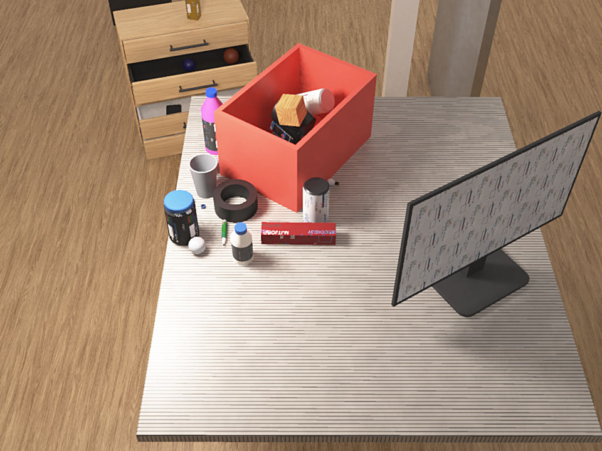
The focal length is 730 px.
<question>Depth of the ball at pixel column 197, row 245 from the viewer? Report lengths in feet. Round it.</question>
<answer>6 ft</answer>
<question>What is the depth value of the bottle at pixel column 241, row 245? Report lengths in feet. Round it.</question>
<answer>6 ft</answer>
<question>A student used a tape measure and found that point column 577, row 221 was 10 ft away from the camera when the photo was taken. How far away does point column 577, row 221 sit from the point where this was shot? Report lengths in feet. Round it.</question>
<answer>10 ft</answer>
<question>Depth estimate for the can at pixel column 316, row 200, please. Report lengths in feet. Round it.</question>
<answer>6 ft</answer>
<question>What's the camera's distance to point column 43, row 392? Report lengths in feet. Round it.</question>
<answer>8 ft</answer>
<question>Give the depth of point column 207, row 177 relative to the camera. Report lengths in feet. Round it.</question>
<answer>6 ft</answer>
